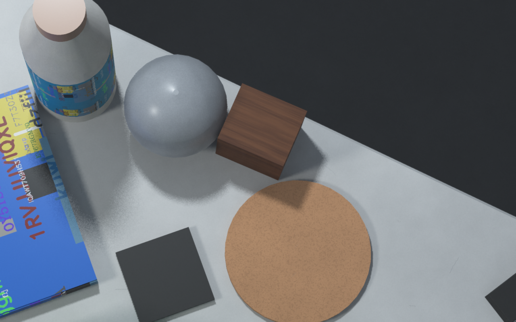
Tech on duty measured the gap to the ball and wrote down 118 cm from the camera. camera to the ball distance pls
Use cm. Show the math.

Depth ≈ 118.0 cm (your figure)
So the depth is 118.0 cm.
